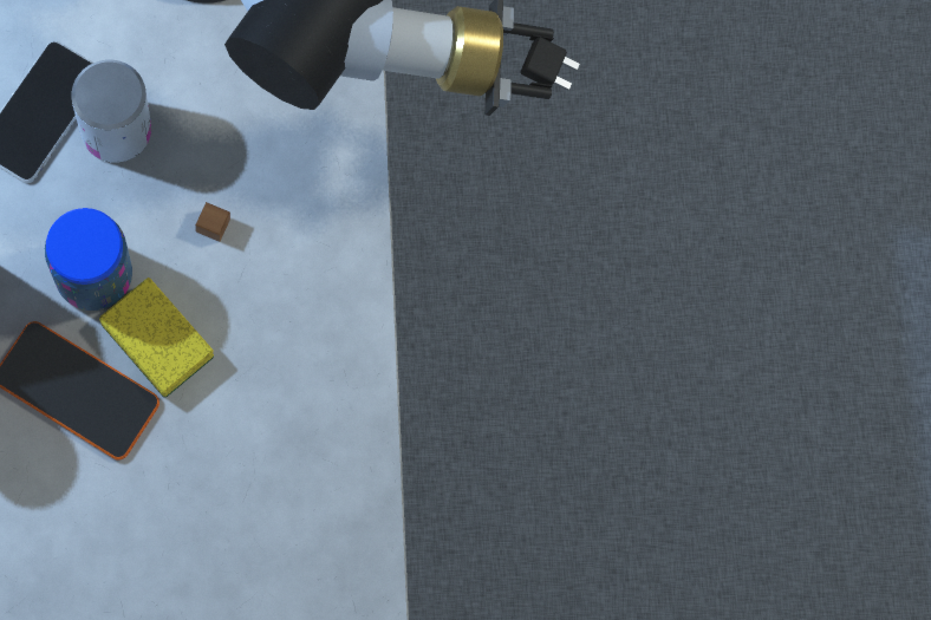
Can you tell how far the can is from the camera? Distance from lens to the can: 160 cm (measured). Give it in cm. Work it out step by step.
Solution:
Distance from the camera = 160.0 cm, as given
So the depth is 160.0 cm.
